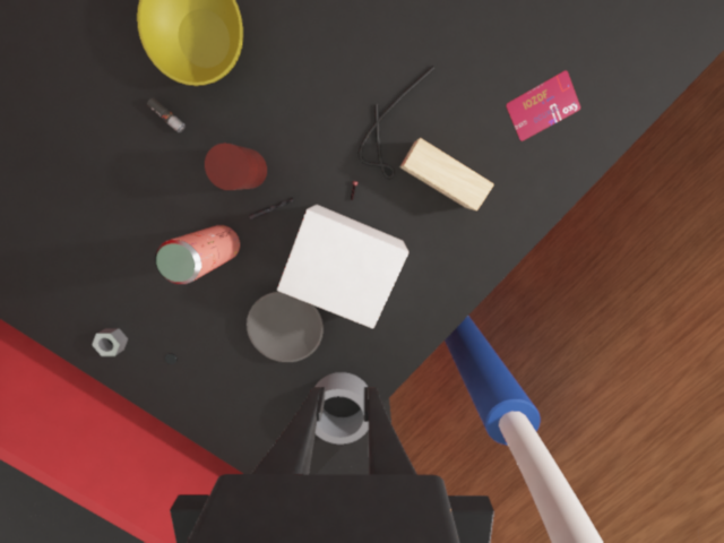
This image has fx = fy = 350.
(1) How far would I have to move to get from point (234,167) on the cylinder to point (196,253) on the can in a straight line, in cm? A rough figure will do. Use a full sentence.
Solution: Between point (234,167) on the cylinder and point (196,253) on the can, the distance is 12 centimetres.
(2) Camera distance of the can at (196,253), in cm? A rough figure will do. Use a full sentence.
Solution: The can at (196,253) sits 40 centimetres from the camera.
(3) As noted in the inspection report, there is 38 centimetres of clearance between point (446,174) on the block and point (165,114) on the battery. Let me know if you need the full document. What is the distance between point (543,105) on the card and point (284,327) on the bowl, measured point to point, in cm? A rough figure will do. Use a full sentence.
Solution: The Euclidean distance from point (543,105) on the card to point (284,327) on the bowl measures 49 centimetres.
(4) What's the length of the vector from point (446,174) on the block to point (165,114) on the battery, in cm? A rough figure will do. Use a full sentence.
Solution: From point (446,174) on the block to point (165,114) on the battery it is 38 centimetres.
